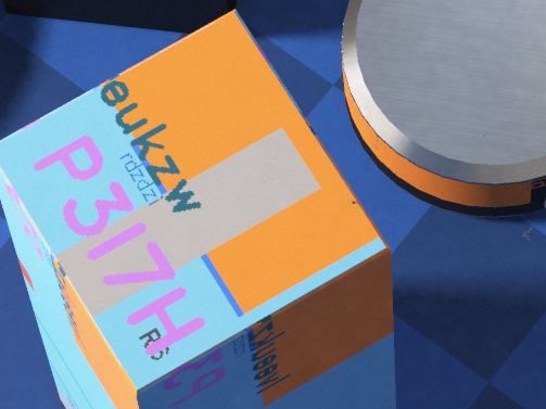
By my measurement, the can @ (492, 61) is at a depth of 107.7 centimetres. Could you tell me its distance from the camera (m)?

1.077 m

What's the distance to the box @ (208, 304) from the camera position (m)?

Around 0.886 m

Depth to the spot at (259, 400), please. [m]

Around 0.934 m

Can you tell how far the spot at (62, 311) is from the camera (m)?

Around 0.938 m

